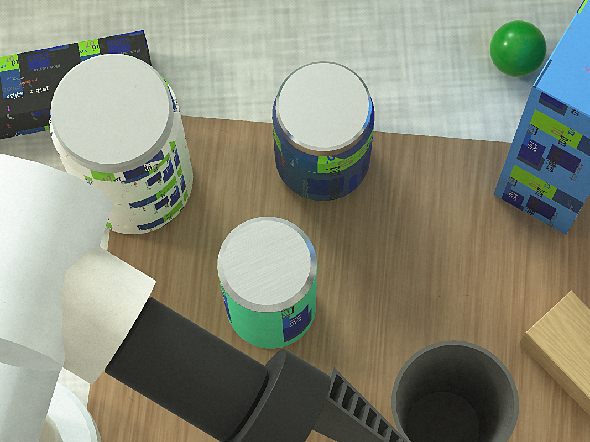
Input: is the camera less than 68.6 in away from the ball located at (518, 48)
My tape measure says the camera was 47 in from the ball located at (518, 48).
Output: Yes.
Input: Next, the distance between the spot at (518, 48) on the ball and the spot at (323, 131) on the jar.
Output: Straight line: 7.4 in.
